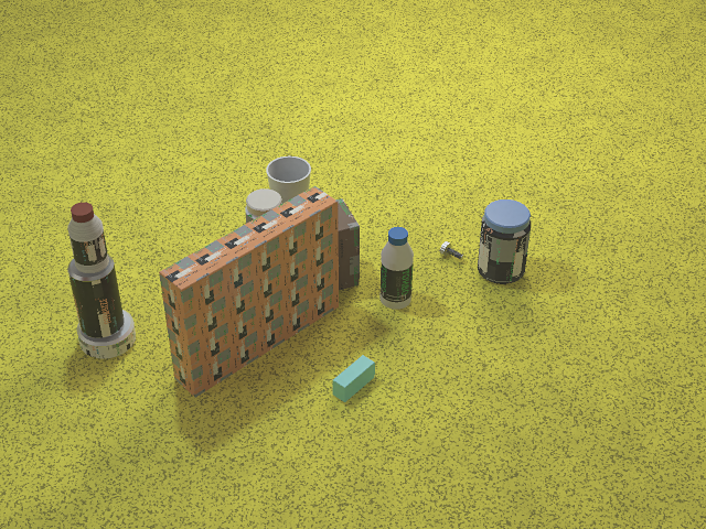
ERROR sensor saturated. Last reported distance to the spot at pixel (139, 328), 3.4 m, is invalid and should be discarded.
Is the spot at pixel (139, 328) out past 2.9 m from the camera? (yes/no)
No.
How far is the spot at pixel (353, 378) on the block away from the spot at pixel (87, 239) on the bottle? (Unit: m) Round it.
0.4
